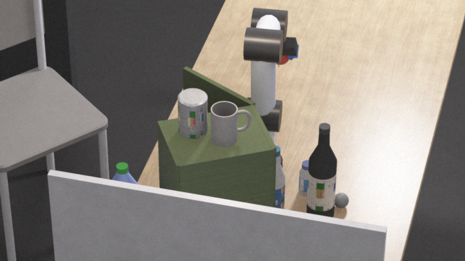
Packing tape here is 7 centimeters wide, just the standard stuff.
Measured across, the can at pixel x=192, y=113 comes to 7 centimeters.
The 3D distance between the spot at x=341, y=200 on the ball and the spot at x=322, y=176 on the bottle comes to 15 centimeters.
